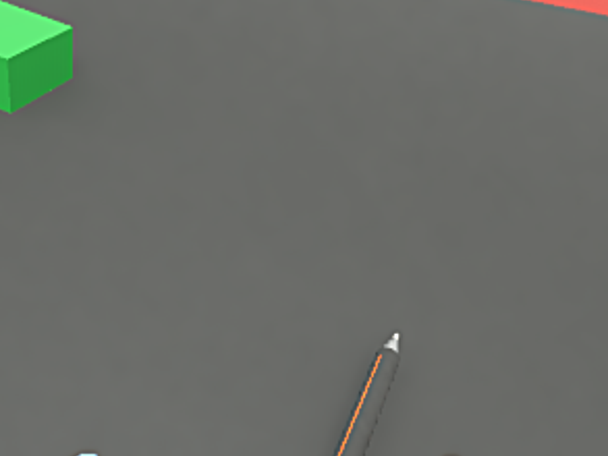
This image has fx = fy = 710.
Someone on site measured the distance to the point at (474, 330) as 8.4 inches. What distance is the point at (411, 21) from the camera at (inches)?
16.3 inches
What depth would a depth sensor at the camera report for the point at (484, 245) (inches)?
9.8 inches
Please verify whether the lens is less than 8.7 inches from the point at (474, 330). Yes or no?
yes
